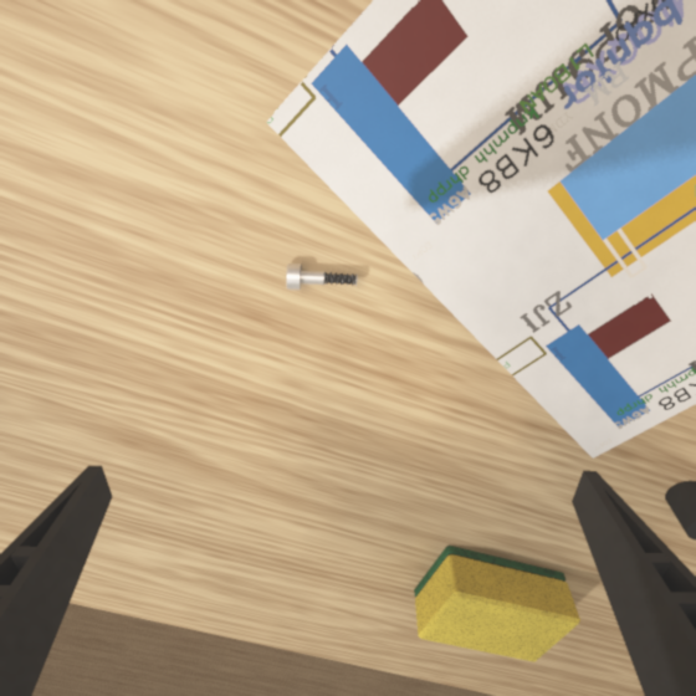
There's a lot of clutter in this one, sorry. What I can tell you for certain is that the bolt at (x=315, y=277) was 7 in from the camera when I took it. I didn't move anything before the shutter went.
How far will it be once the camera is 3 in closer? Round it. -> 4 in.
